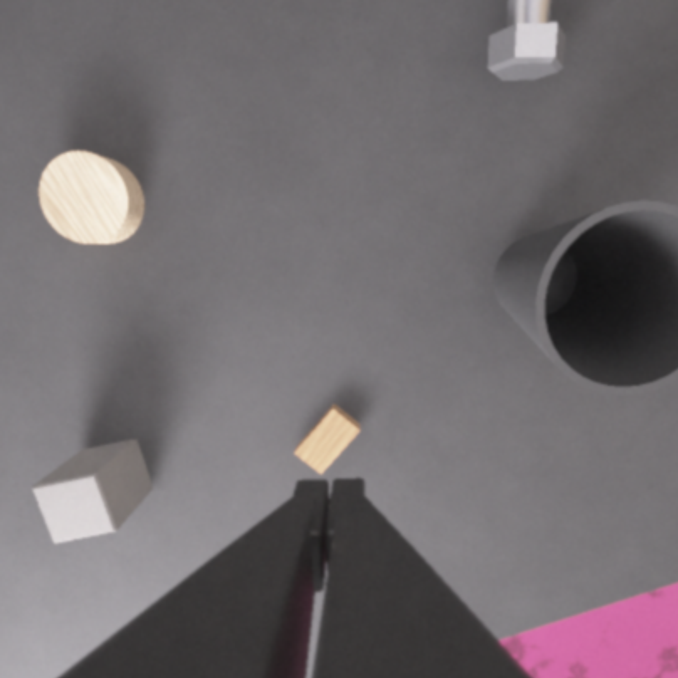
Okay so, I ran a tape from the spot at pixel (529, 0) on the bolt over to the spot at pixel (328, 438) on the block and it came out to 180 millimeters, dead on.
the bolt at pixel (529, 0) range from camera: 191 millimeters
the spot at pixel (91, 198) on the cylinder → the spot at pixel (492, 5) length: 168 millimeters
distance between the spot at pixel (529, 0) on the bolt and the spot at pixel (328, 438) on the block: 180 millimeters
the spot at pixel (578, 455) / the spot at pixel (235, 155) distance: 196 millimeters
